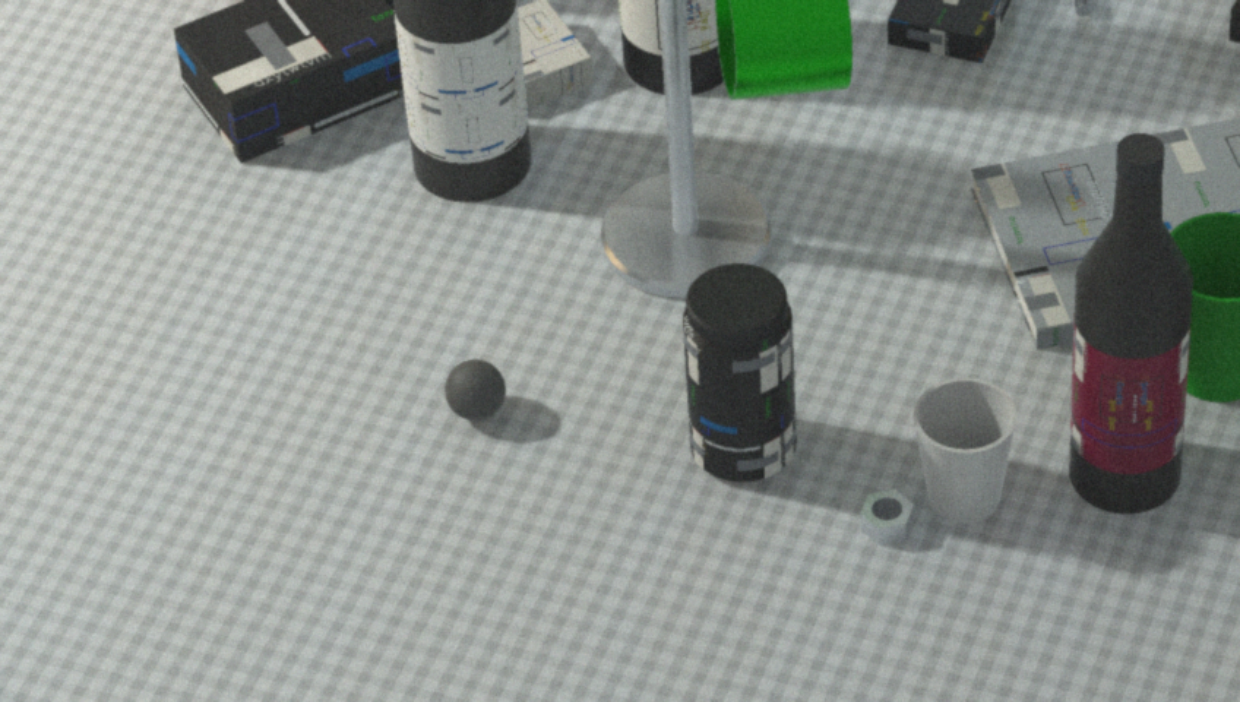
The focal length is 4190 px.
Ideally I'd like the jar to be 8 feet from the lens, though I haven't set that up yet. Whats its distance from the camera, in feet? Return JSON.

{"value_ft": 9}

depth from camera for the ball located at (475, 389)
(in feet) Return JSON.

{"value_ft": 9}

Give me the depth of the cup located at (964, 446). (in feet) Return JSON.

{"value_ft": 9}

